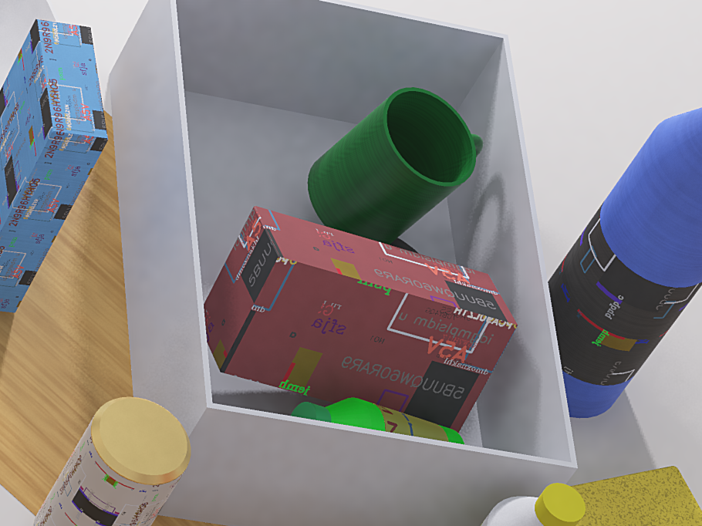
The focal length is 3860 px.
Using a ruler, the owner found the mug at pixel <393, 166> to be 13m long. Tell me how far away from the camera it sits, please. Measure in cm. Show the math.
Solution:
13m can't be right, so I'll go by the picture.
Real size ≈ 12.0 cm
Edge pixels: (327, 226), (456, 112)
Apparent size = sqrt((456 - 327)^2 + (226 - 112)^2) = 172 px
Distance from the camera = focal length * real size / apparent size = 3860 * 12.0 / 172 = 269.3 cm
